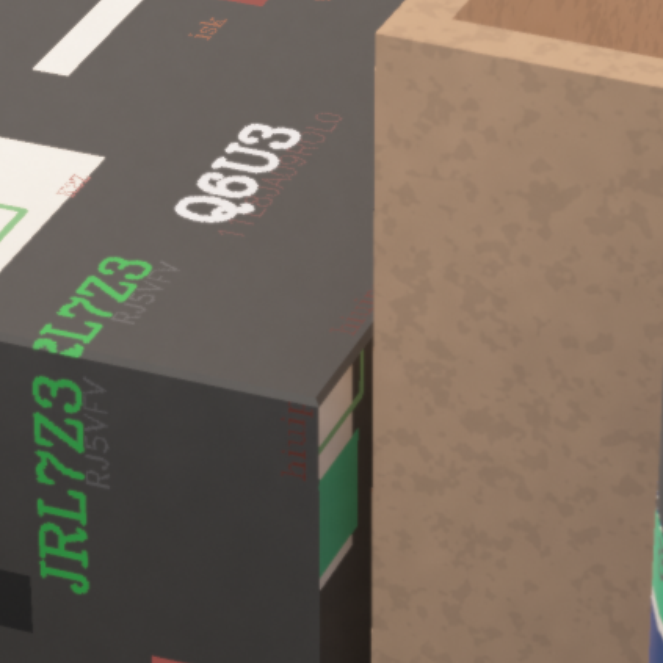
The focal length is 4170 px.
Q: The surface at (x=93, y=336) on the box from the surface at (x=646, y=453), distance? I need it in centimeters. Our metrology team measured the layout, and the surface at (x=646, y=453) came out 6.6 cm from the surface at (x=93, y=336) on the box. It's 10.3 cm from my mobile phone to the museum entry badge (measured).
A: 6.6 cm
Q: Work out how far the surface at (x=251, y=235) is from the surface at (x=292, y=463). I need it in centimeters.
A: 3.7 cm
